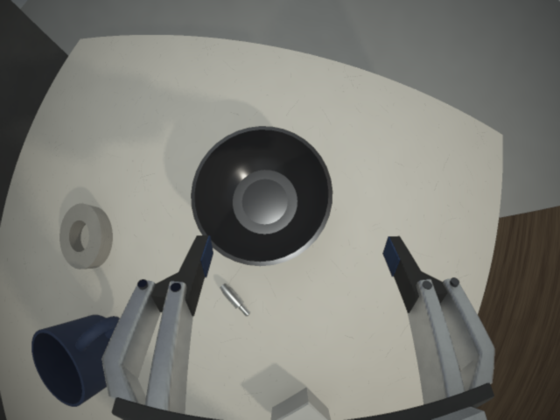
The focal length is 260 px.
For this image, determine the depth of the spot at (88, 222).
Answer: 20.6 centimeters
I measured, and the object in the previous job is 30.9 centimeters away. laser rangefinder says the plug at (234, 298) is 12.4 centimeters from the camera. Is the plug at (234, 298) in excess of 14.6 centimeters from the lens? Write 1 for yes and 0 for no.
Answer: 0
